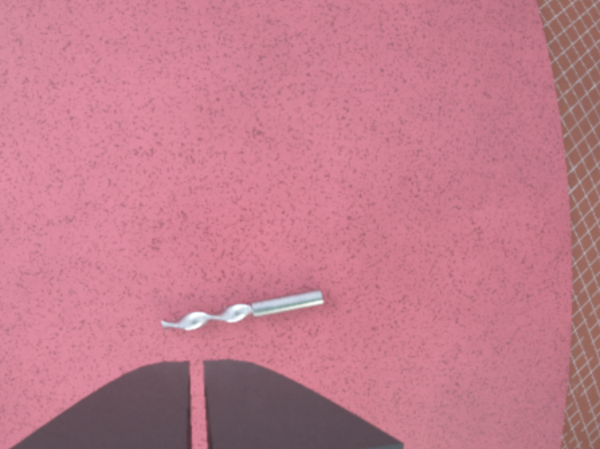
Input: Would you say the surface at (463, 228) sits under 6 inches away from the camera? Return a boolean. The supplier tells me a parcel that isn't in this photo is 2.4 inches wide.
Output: False.
